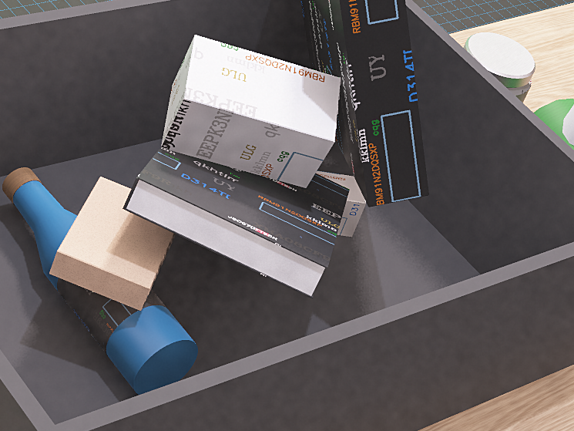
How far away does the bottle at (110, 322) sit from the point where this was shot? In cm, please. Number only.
126
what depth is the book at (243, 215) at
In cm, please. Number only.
125
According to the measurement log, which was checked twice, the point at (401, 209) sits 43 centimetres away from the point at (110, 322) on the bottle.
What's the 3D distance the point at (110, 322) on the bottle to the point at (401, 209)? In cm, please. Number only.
43
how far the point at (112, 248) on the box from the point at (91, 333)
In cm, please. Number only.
8
